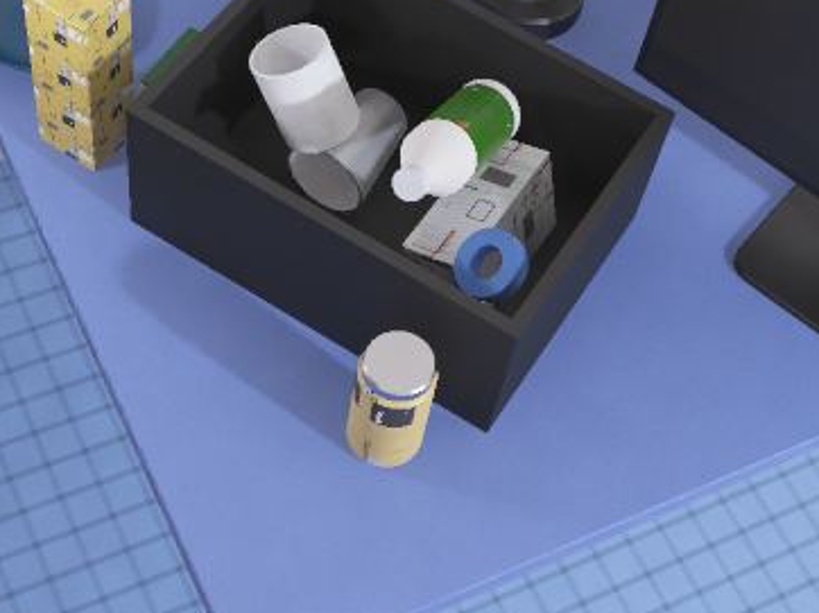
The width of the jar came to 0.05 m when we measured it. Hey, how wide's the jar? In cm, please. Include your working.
Physical size ≈ 5.0 cm (your figure)
There's nothing to calculate: the width is 5.0 cm.
